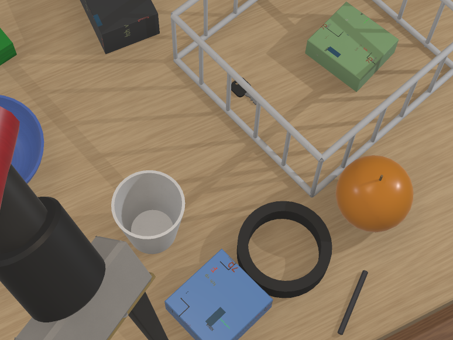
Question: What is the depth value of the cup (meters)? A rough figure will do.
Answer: 0.99

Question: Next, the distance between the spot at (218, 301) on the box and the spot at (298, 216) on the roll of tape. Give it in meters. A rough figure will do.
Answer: 0.13

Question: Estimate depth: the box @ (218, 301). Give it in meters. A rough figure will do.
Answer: 0.92

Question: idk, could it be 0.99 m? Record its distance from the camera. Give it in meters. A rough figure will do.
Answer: 0.92

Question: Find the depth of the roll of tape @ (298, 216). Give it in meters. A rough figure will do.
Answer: 0.98

